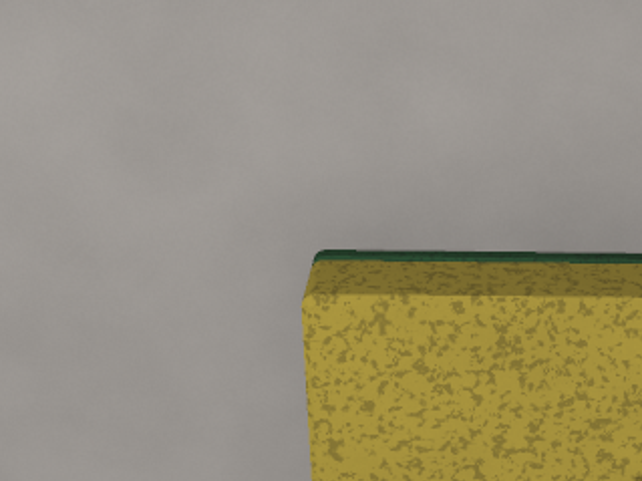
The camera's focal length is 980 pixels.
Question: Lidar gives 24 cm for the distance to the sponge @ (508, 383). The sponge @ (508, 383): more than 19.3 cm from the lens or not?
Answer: Yes

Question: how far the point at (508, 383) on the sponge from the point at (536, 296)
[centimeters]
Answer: 2.4

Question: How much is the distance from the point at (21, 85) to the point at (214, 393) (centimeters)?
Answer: 9.6

